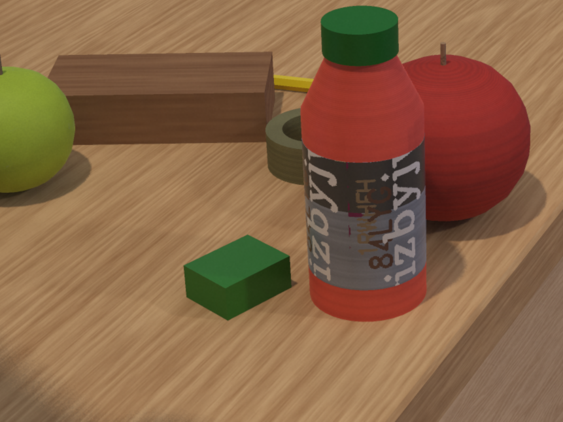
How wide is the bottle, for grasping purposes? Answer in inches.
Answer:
1.9 in
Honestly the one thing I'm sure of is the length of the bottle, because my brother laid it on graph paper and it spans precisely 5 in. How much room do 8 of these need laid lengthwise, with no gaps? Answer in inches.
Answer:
40 in
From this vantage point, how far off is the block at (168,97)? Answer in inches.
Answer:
30.7 in
